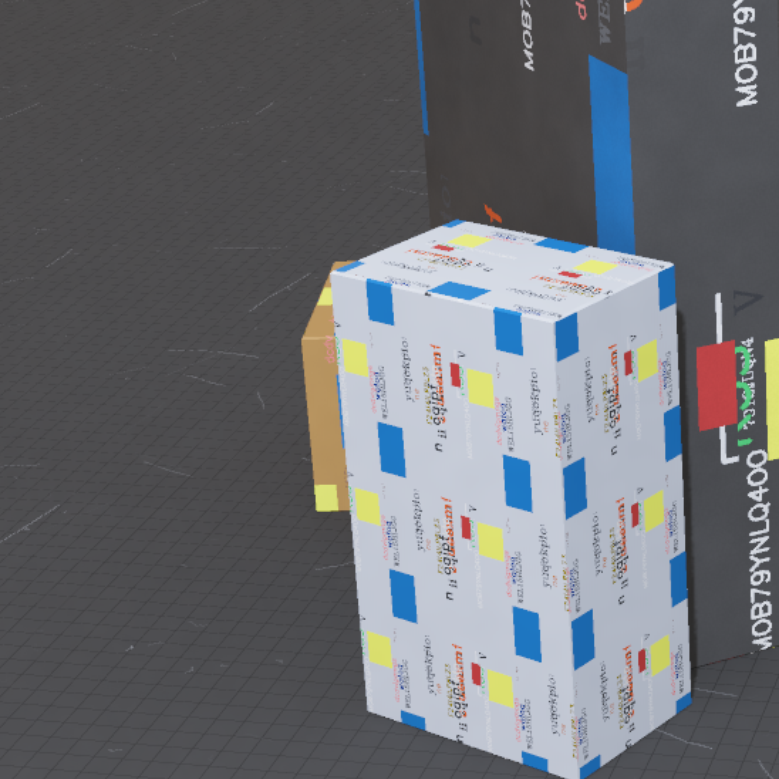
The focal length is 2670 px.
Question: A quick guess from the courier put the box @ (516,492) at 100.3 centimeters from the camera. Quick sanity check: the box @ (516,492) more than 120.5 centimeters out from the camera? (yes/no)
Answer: no

